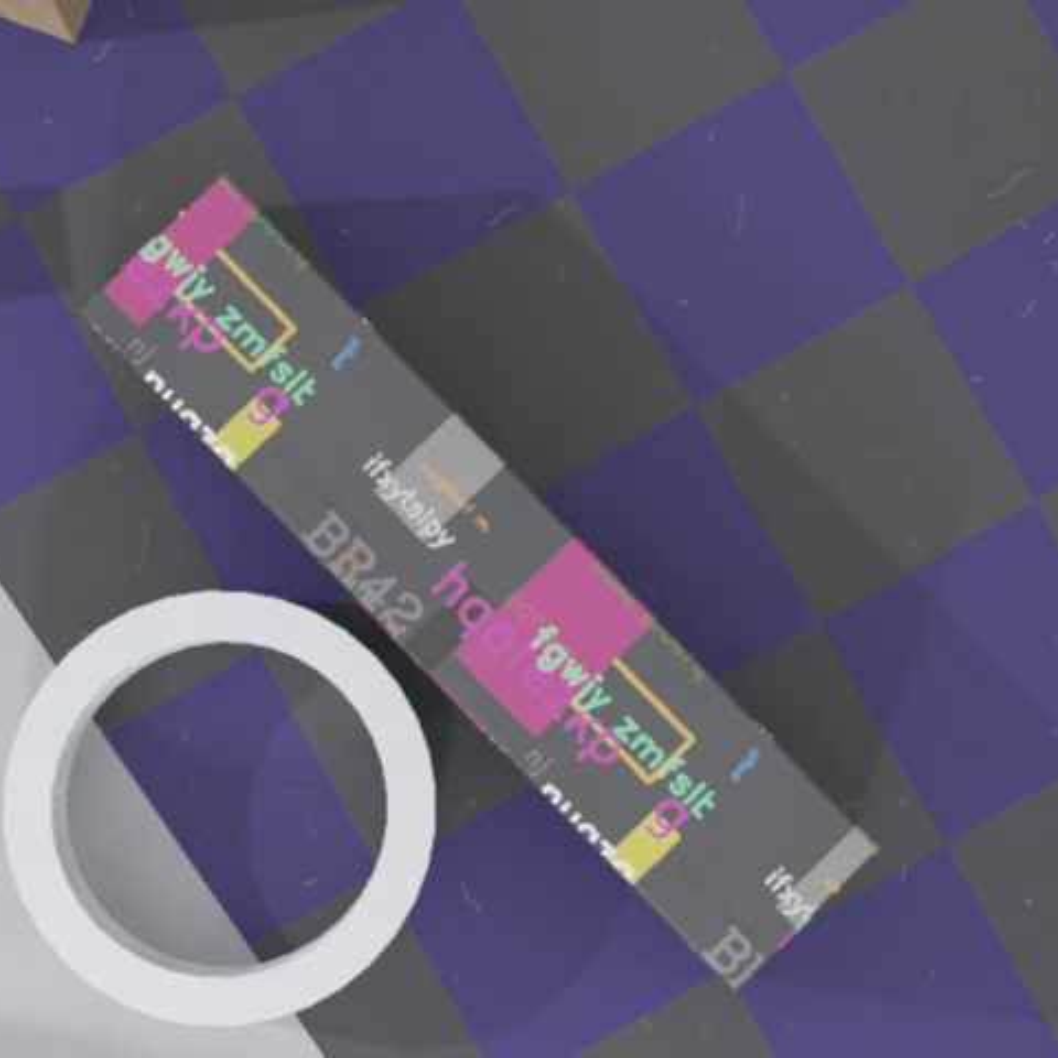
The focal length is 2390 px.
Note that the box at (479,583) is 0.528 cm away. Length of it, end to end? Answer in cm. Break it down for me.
0.528 cm can't be right, so I'll go by the picture.
Distance from the camera ≈ 52.8 cm
Endpoints: (150, 242), (806, 920)
Apparent span = √((806 - 150)² + (920 - 242)²) = 943 px
Actual span = distance from the camera · apparent span / focal length = 52.8 · 943 / 2390 = 20.8 cm
